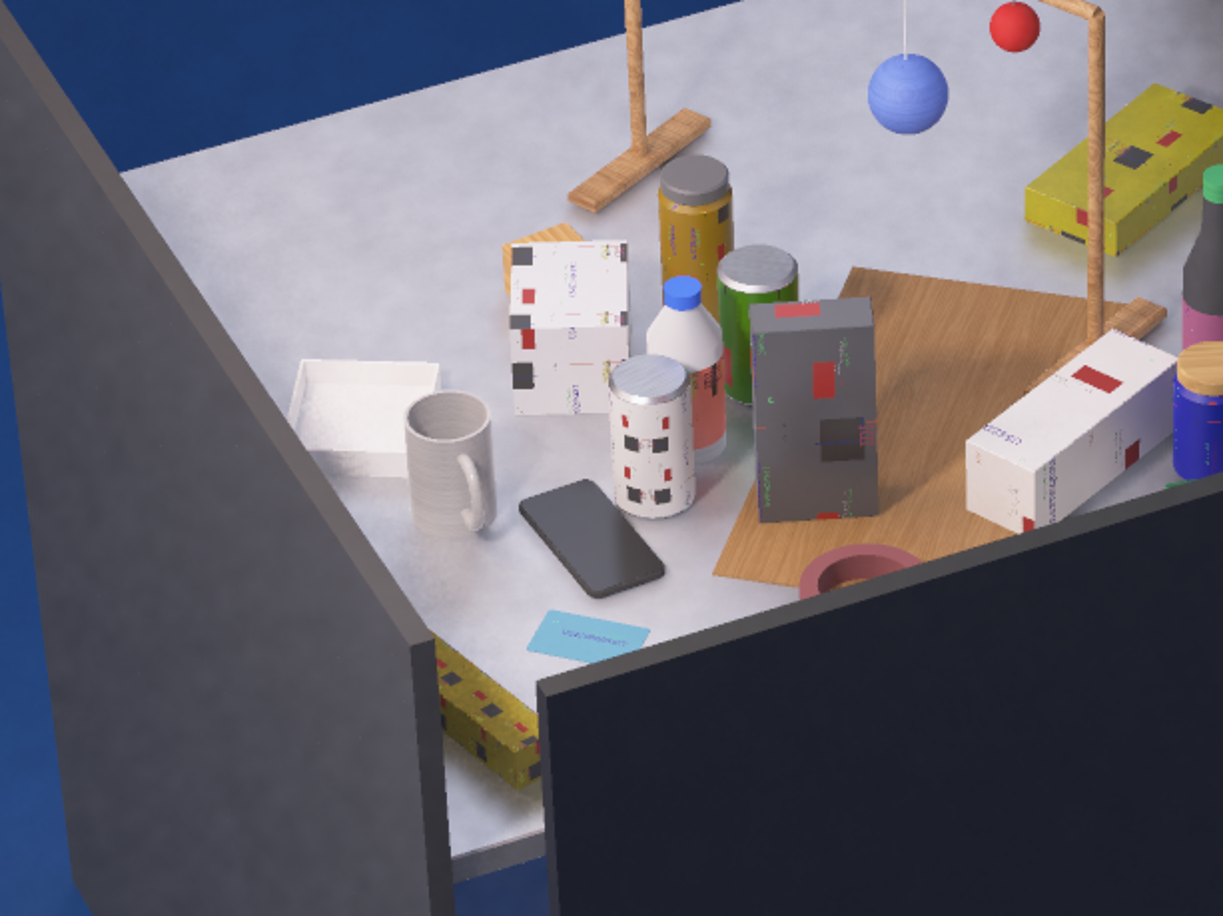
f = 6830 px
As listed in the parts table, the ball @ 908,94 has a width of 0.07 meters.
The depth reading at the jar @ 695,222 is 6.19 meters.
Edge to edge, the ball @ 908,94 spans 0.07 meters.
